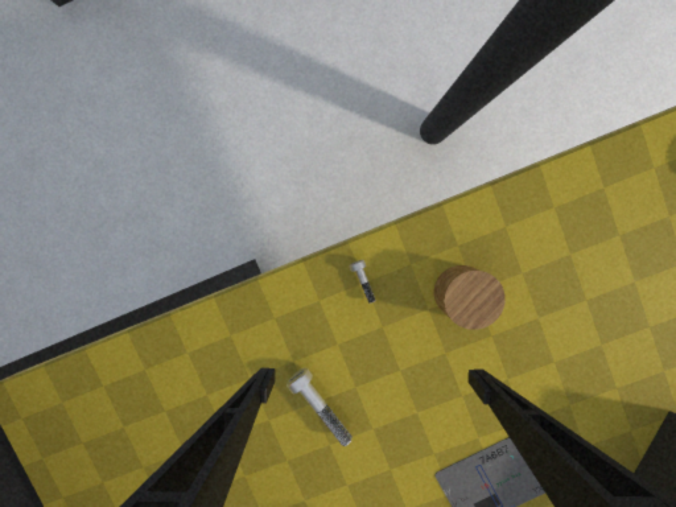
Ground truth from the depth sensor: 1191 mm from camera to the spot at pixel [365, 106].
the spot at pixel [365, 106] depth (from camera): 1191 mm
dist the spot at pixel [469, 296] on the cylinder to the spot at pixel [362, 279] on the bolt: 80 mm
